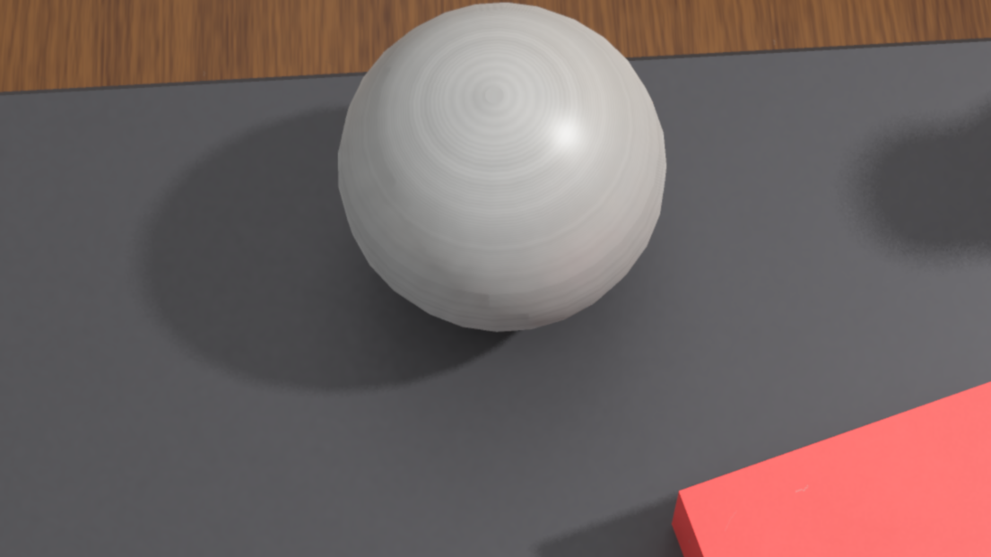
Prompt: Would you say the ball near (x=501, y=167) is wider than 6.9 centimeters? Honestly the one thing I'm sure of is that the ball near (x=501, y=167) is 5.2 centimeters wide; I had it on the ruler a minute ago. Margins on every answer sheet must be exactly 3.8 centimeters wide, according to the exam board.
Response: no

